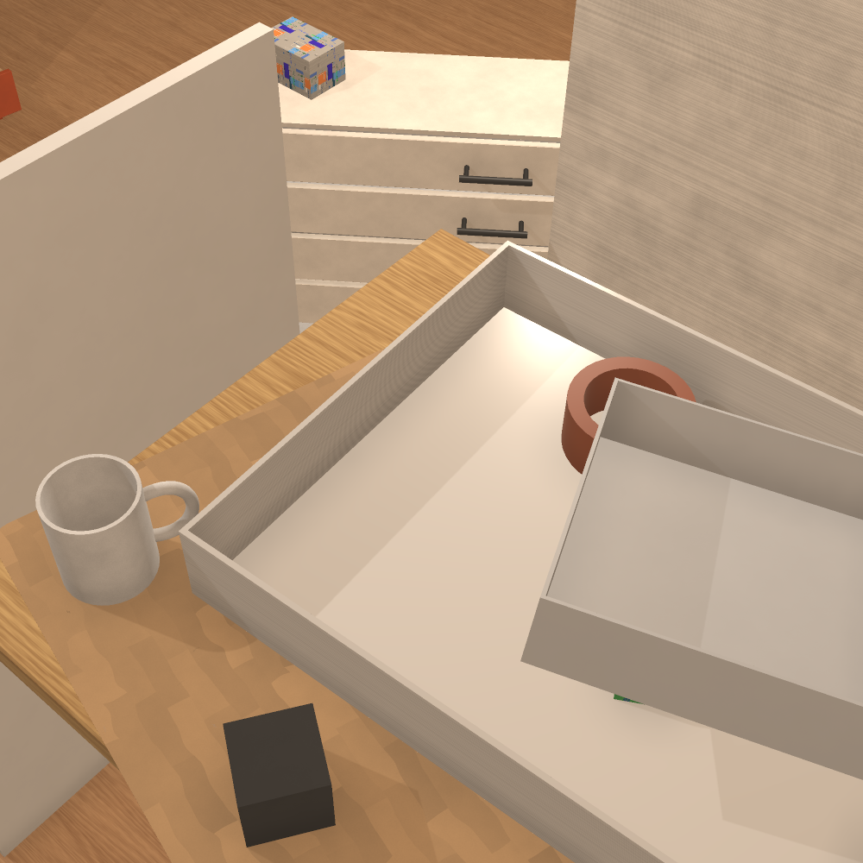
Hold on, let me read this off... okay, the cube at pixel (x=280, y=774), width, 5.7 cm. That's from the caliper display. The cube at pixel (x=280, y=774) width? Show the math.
True size = 5.7 cm (from the question)
There's nothing to calculate: the width is 5.7 cm.
